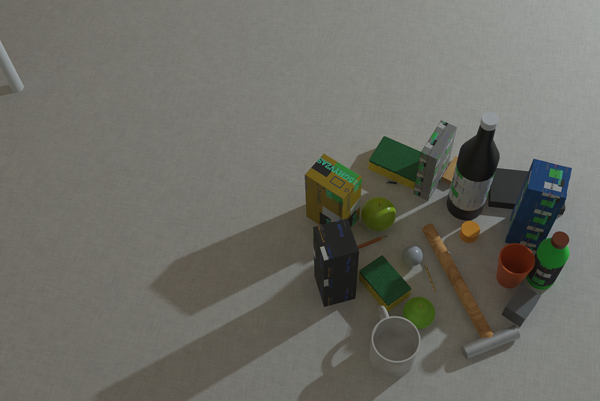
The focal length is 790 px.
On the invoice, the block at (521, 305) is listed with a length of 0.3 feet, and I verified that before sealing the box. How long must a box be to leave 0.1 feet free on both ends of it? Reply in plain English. It works out to 0.5 feet.
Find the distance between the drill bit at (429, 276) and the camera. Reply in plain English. The depth of the drill bit at (429, 276) is 6.8 feet.
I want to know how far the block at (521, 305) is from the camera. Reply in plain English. The range from the camera to the block at (521, 305) is 6.4 feet.
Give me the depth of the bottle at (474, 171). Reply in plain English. The bottle at (474, 171) sits 6.4 feet from the camera.
